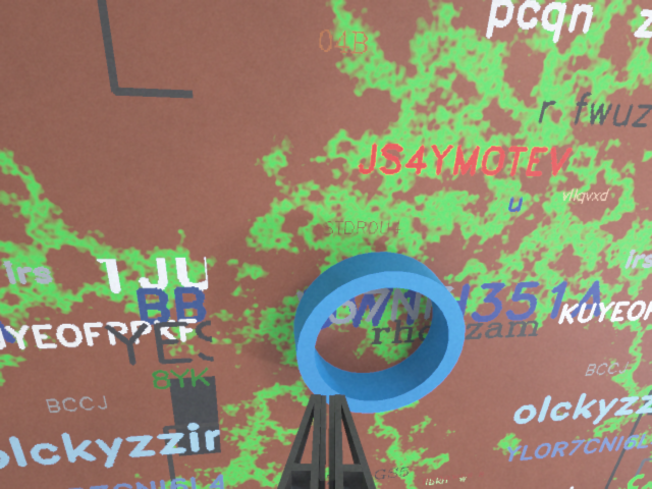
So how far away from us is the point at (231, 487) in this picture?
The distance between the lens and the point at (231, 487) is 284 mm.
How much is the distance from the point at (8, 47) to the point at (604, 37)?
In the real scene, the point at (8, 47) and the point at (604, 37) are separated by 267 mm, point to point.
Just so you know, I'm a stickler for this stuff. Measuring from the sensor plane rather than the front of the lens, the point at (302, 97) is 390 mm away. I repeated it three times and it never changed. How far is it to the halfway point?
Going by the figure you gave, it's 195 mm.
